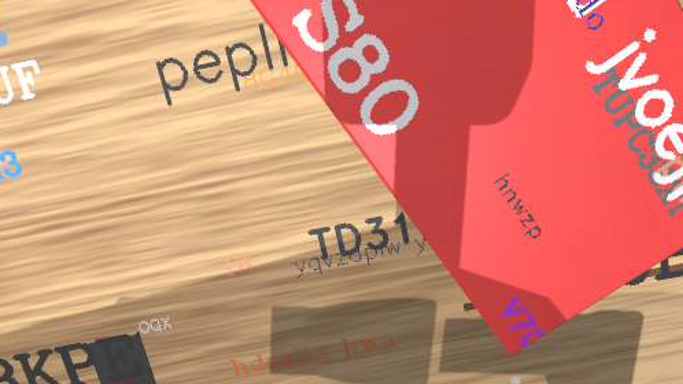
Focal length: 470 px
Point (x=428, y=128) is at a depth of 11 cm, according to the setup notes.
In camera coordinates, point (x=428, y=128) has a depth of 11 cm.
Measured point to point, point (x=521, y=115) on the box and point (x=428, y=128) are 2 cm apart.
